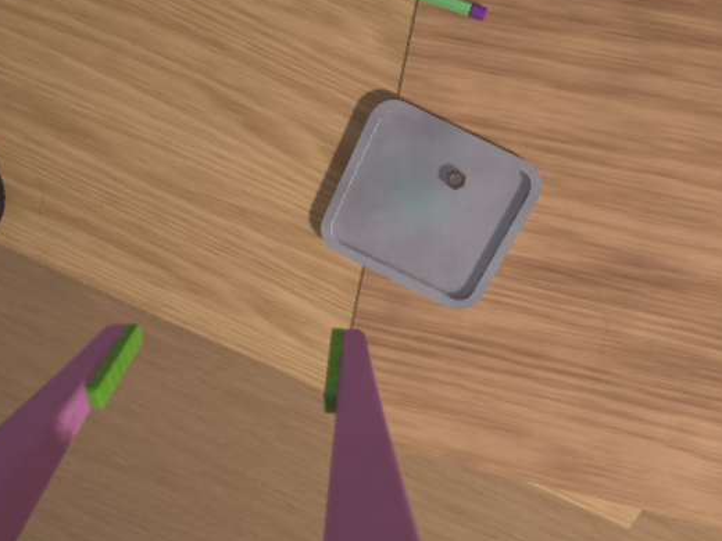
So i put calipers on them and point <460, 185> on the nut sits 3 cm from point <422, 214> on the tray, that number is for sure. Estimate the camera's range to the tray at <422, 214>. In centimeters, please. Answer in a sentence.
It's 34 centimetres away.
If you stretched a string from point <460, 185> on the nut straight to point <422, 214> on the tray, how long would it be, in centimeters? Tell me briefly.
Using the given value, 3 centimetres.
